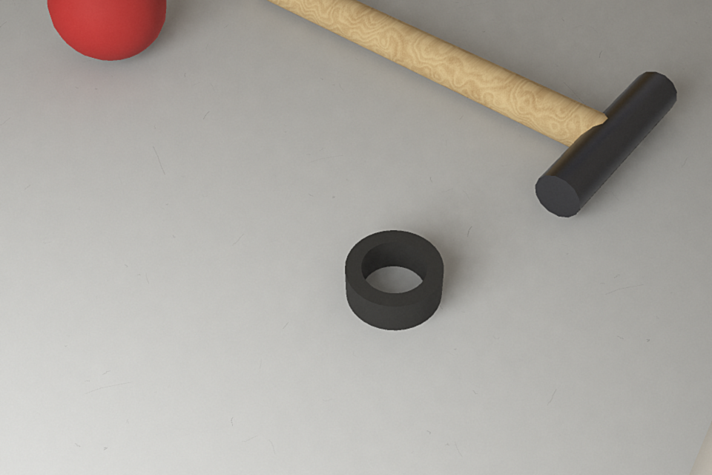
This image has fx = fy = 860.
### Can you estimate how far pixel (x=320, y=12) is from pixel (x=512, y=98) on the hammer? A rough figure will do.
Approximately 0.15 meters.

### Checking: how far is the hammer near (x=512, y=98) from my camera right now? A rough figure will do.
Approximately 0.5 meters.

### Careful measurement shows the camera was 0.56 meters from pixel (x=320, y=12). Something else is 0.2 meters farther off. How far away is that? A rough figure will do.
0.76 meters.

